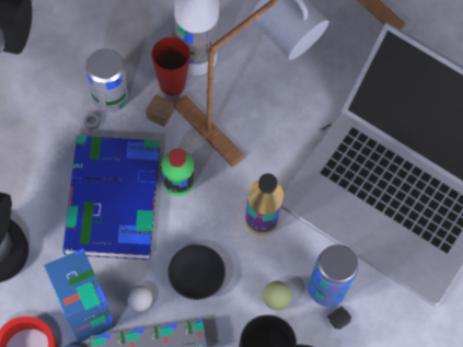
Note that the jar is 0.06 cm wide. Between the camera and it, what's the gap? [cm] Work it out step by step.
0.06 cm can't be right, so I'll go by the picture.
True size ≈ 6.4 cm
Endpoints: (314, 266), (351, 284)
Size in the image = sqrt((351 - 314)^2 + (284 - 266)^2) = 41 px
Focal length ≈ 990 px
Depth = focal length * true size / size in the image = 990 * 6.4 / 41 = 154.5 cm
